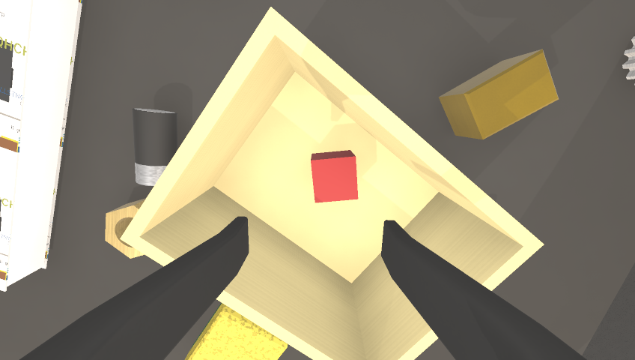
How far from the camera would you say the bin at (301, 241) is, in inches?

8.2 in

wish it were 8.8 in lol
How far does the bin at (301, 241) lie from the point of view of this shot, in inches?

8.2 in

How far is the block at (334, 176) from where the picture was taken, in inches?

6.4 in

